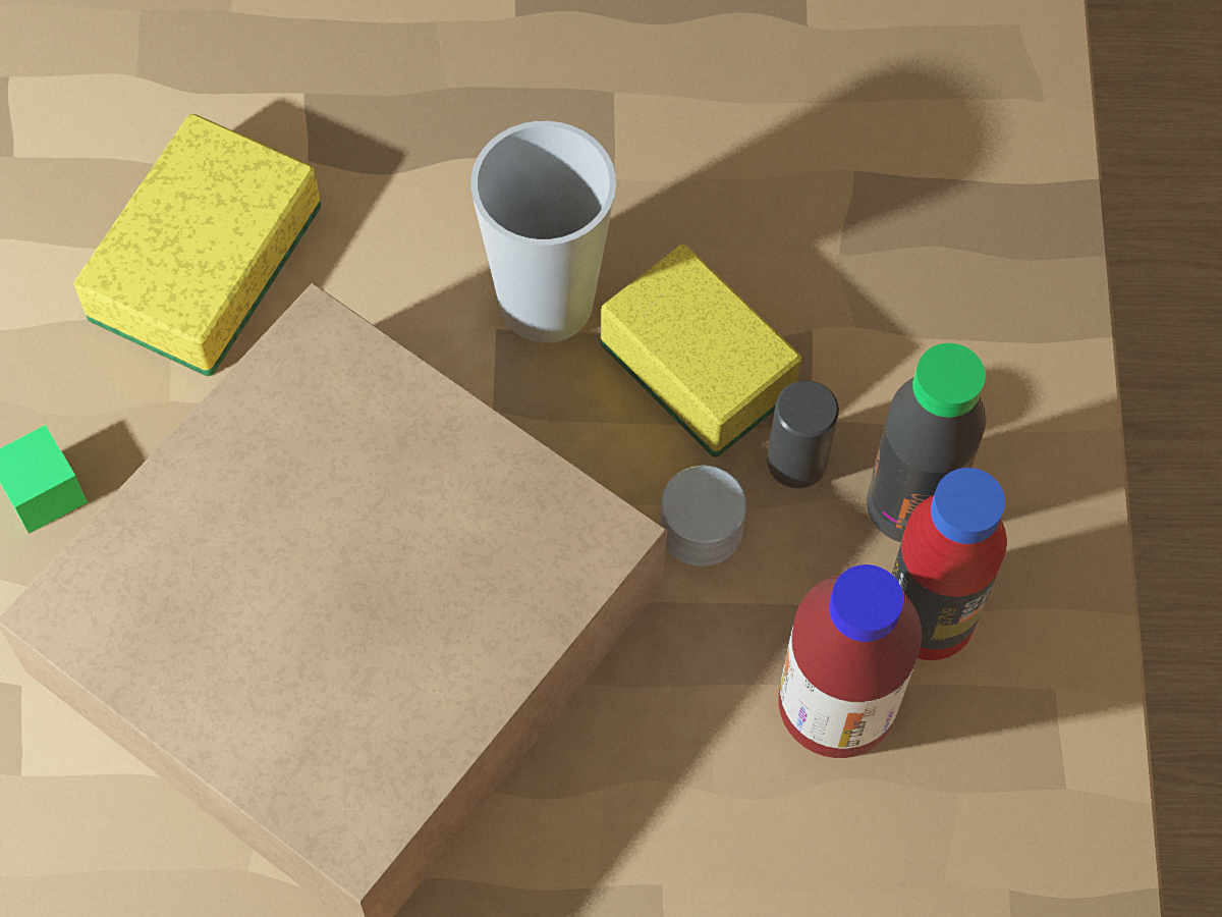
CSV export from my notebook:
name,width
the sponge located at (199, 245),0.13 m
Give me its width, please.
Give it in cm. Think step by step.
Physical size = 13.0 cm (from the question)
No estimate is needed, so the answer is 13.0 cm.
